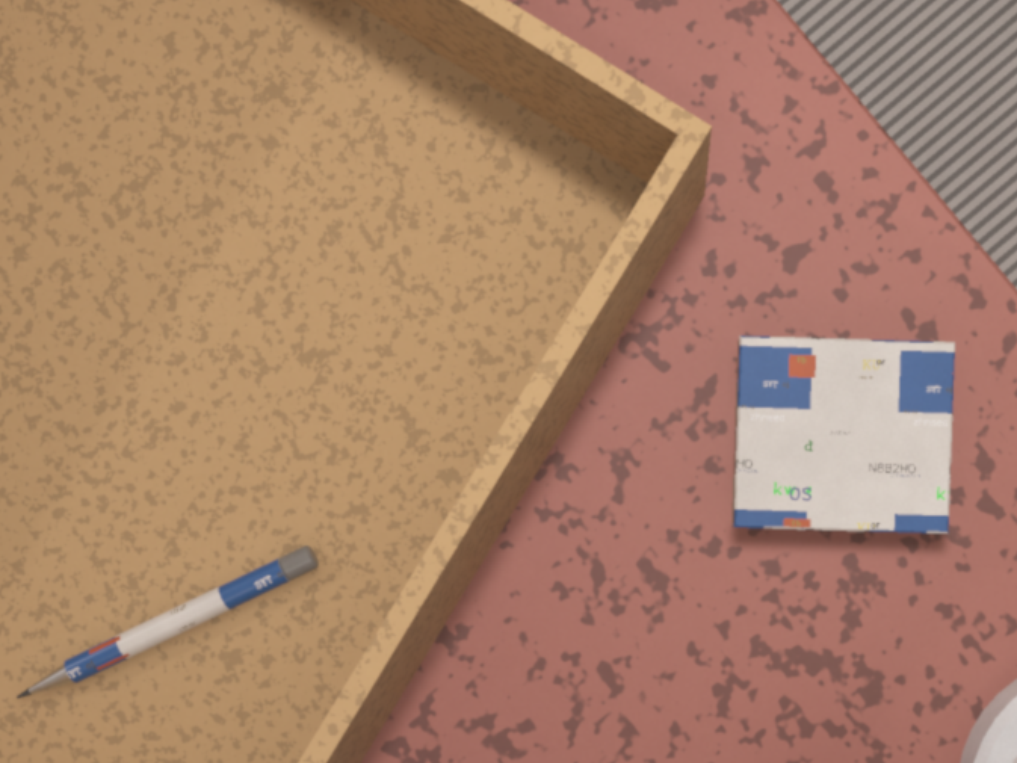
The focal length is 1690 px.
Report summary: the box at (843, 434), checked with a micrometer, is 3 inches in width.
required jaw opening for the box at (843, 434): 3 inches
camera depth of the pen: 24 inches
